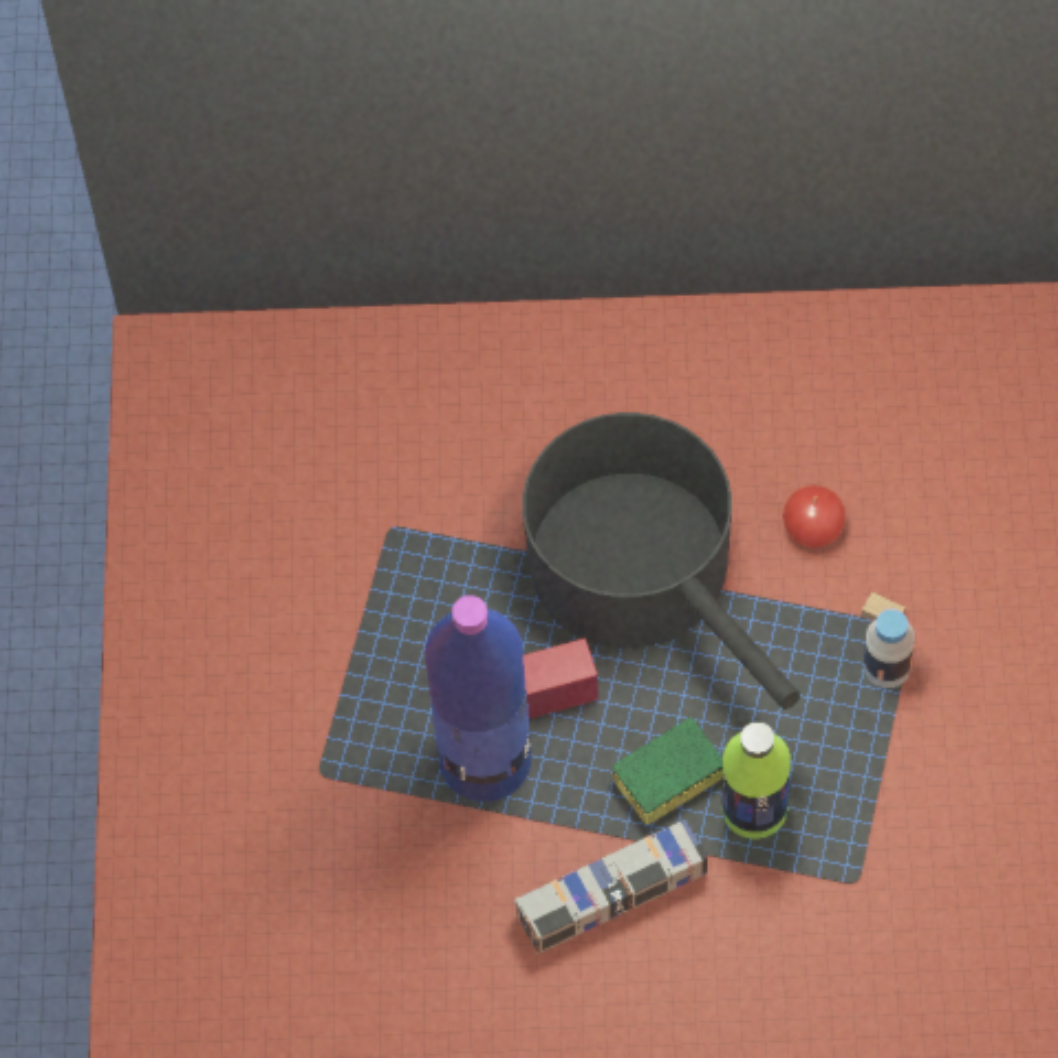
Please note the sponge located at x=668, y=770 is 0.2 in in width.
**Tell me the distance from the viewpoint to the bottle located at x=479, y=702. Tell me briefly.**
Approximately 11.4ft.

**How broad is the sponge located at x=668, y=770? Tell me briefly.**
I think there's been a mix-up: it looks like 0.2ft, not 0.2 in.

